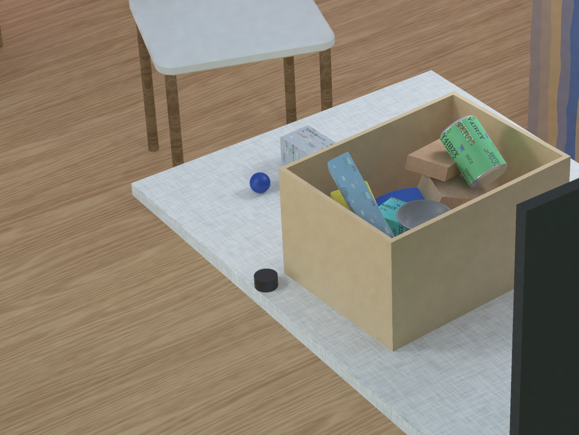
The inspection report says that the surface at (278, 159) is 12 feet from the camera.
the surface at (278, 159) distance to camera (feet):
12
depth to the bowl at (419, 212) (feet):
10.5
